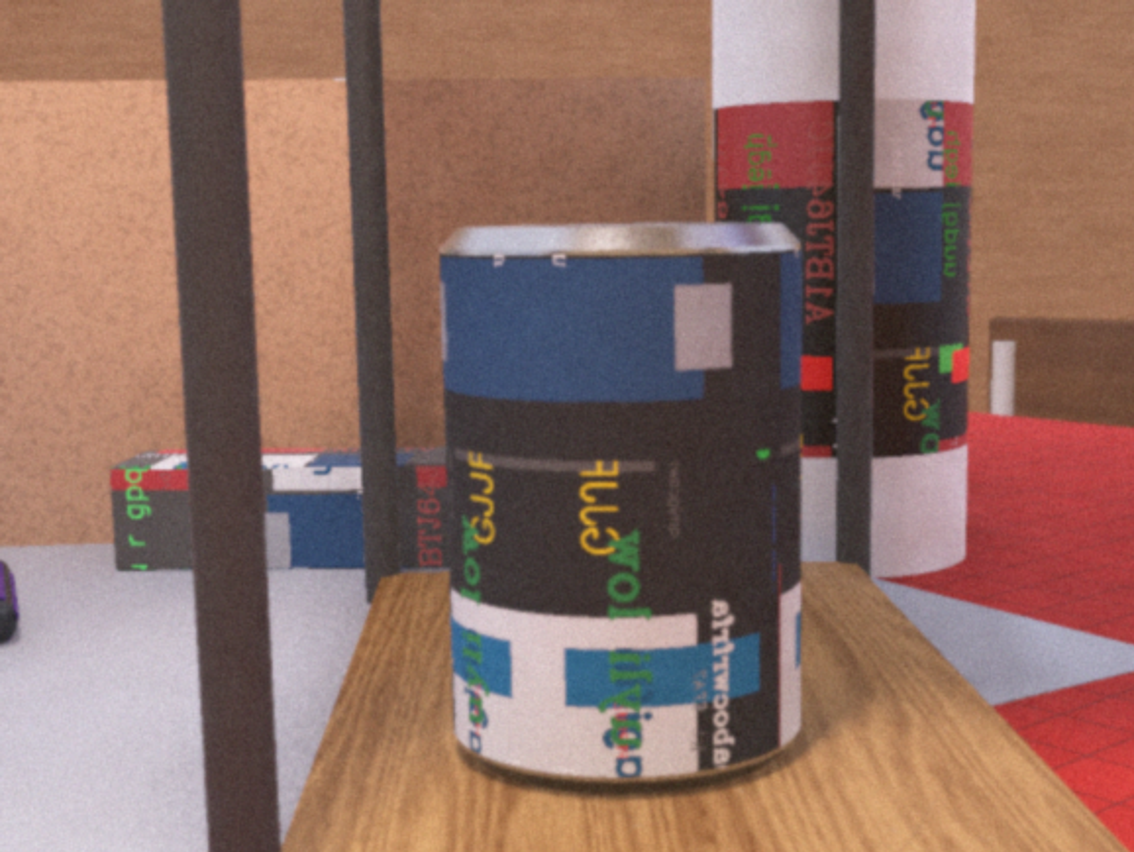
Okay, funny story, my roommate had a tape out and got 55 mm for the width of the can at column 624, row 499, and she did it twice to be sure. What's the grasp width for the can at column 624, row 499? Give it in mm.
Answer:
55 mm
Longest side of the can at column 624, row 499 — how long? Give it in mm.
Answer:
approx. 85 mm
